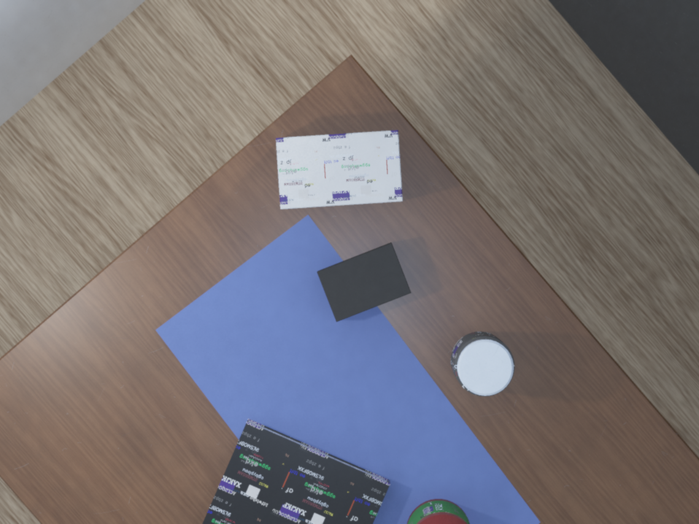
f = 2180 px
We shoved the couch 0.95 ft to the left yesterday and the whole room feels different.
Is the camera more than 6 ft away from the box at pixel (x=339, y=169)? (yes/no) Yes.
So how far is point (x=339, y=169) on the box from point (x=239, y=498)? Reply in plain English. Somewhere around 1.2 ft.
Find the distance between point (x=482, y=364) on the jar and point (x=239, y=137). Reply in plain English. That's roughly 3.3 ft.
